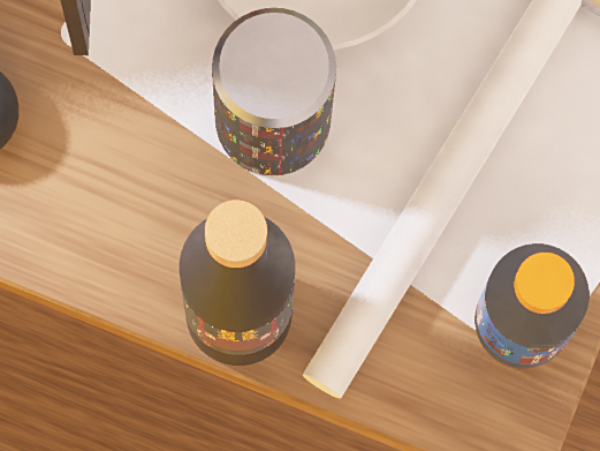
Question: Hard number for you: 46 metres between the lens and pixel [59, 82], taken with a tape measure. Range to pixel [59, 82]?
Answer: It looks closer to 1.57 metres, so I'd double-check that 46 metres.

